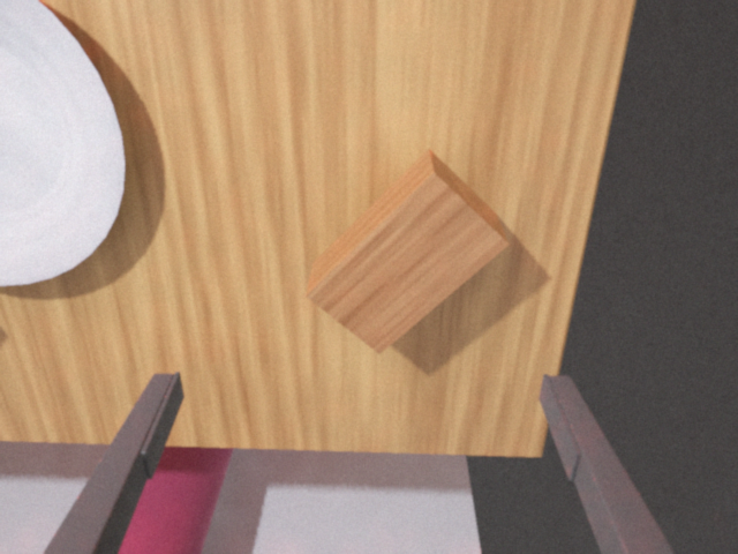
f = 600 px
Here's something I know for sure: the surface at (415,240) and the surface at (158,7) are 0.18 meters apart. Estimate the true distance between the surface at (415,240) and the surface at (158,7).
0.18 meters
